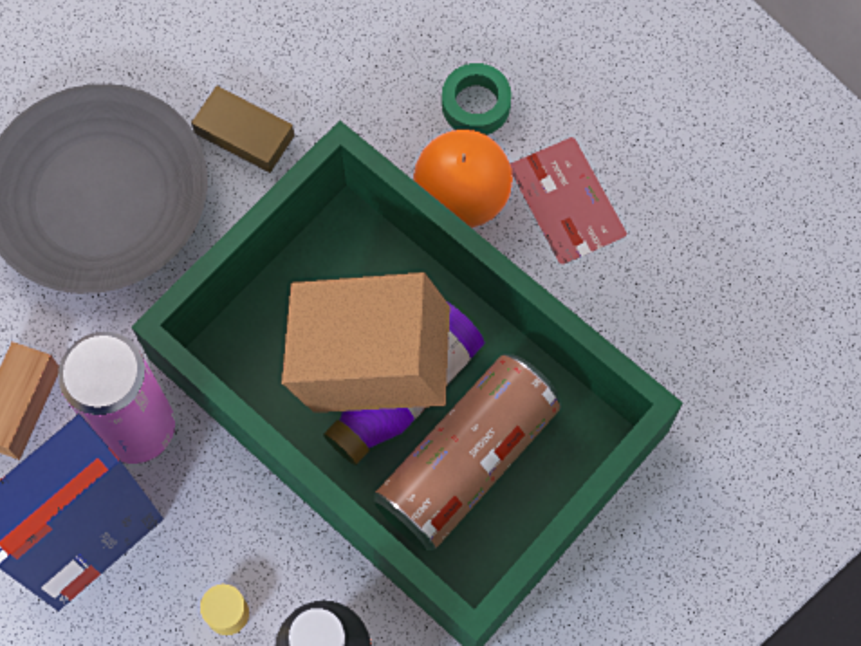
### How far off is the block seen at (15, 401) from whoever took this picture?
Somewhere near 1120 millimeters.

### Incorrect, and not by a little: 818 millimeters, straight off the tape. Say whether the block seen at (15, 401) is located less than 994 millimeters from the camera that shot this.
yep

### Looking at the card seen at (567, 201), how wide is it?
39 millimeters

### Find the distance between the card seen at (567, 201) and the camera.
The depth is 879 millimeters.

